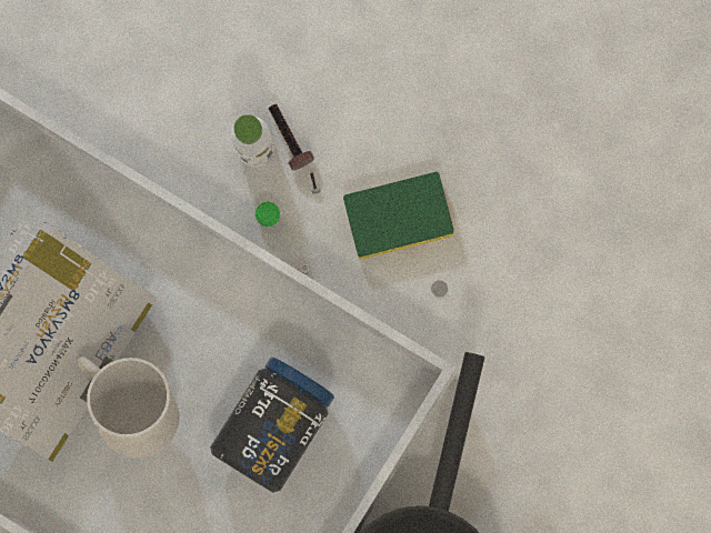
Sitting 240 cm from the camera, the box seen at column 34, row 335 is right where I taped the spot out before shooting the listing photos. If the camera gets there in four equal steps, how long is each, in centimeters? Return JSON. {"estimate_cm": 60}
